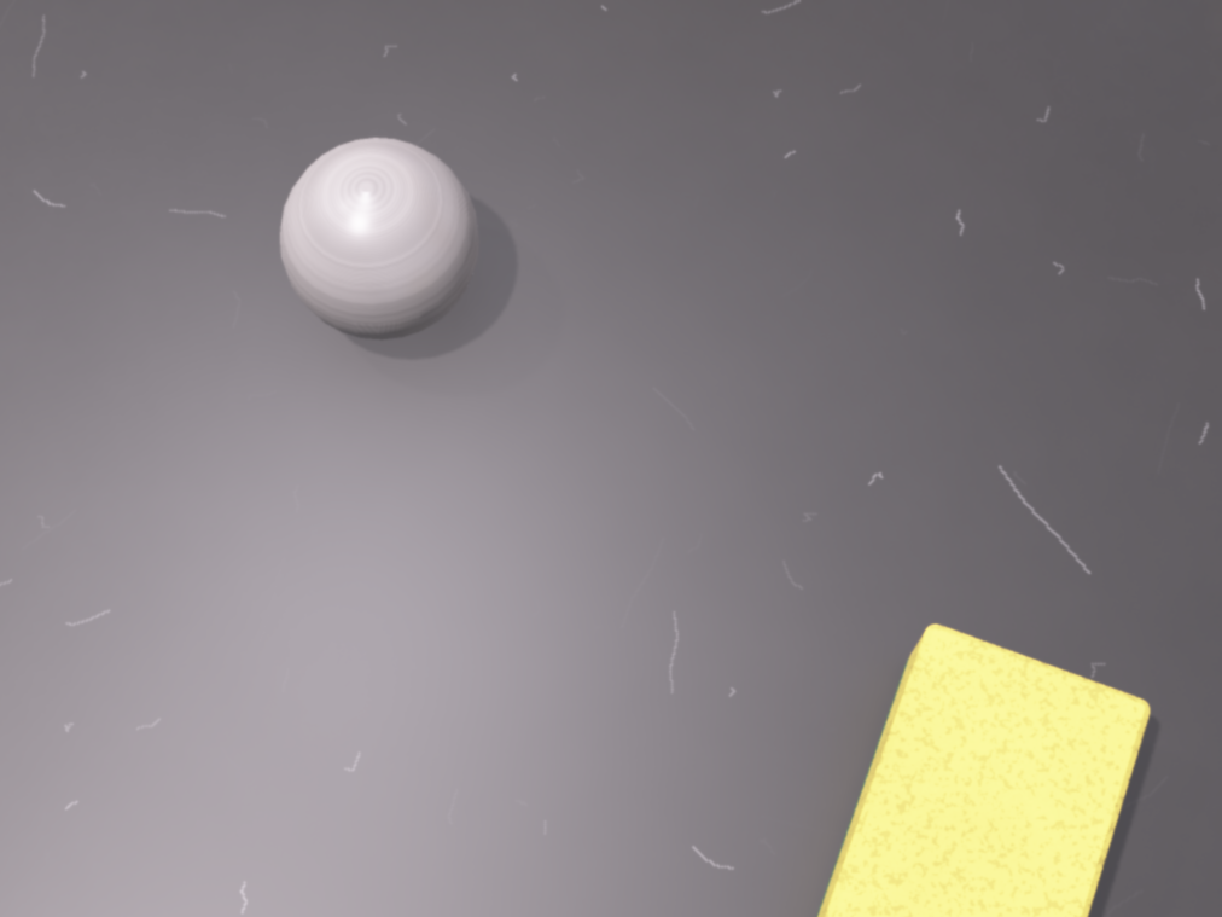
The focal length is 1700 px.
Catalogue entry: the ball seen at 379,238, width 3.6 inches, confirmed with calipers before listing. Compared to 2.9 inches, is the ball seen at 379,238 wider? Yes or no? yes
